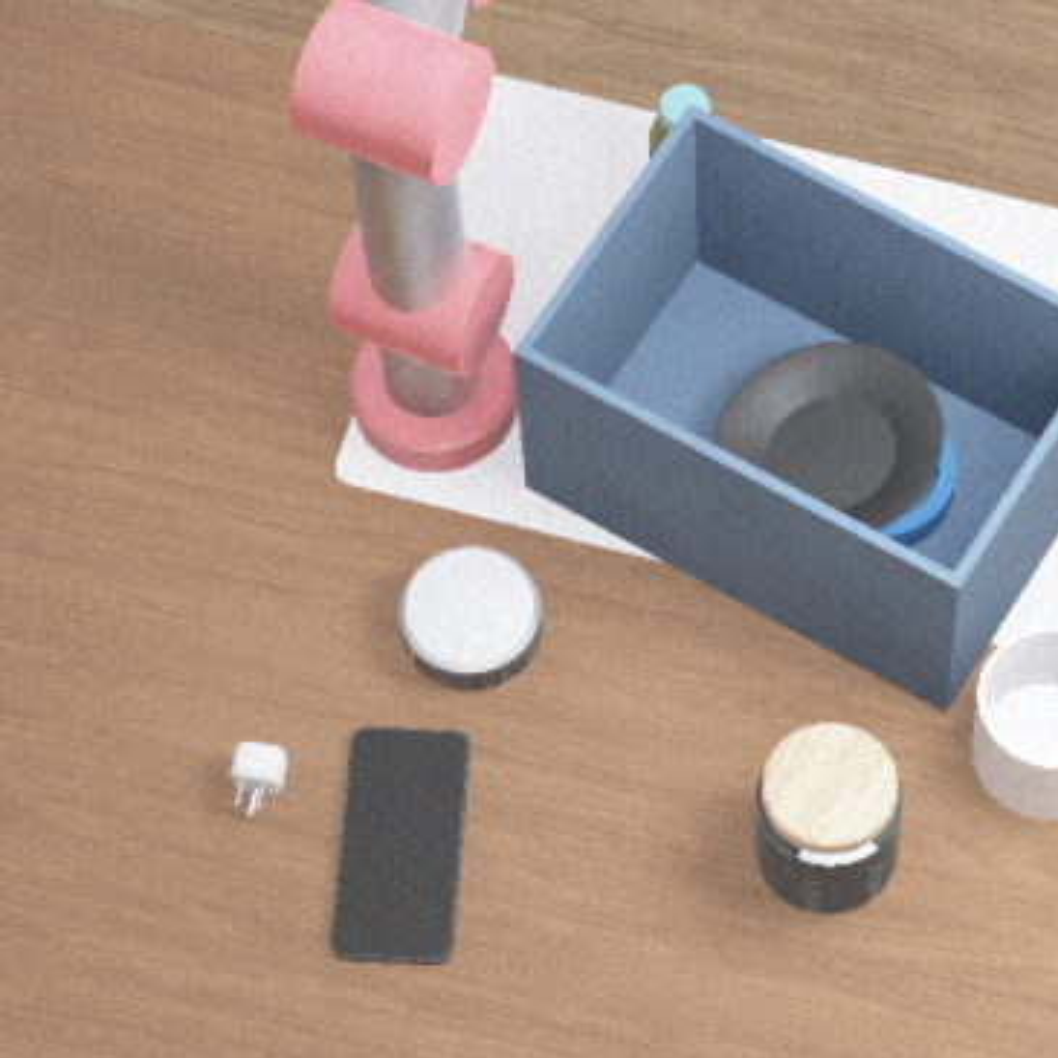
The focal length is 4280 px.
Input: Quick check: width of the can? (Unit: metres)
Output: 0.08
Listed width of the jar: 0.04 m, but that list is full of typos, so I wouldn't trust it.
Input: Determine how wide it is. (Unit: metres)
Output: 0.08
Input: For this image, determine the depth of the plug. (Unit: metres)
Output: 2.53
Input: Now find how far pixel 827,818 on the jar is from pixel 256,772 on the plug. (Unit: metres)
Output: 0.35
